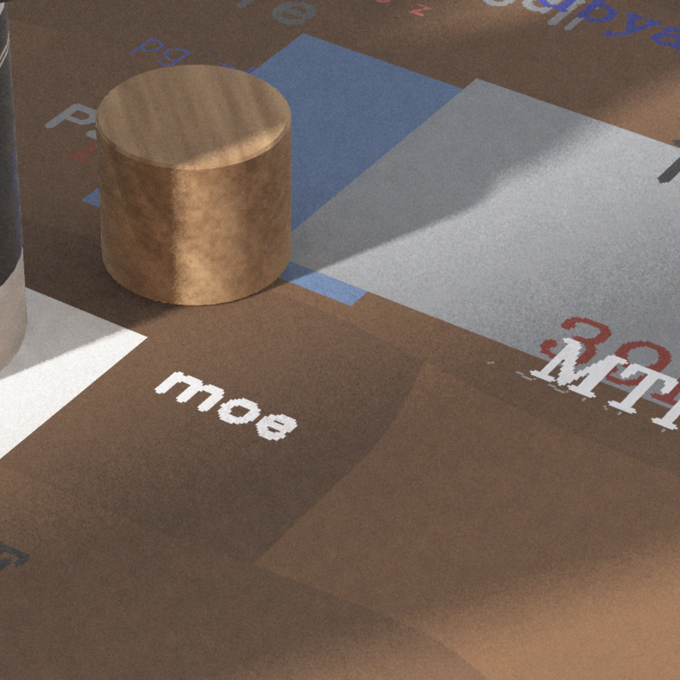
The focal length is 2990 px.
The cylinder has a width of 3 centimeters.
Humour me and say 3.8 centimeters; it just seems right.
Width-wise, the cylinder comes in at 3 centimeters.
